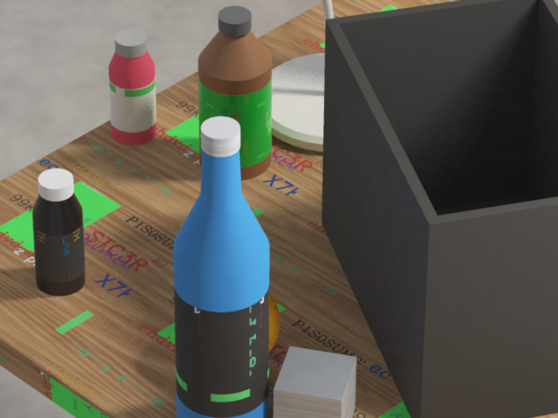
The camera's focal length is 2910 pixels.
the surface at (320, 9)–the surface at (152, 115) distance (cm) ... 28
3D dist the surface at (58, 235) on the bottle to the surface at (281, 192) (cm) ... 25
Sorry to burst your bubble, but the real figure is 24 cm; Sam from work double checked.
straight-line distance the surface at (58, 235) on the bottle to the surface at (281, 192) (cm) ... 24
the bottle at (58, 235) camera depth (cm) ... 235
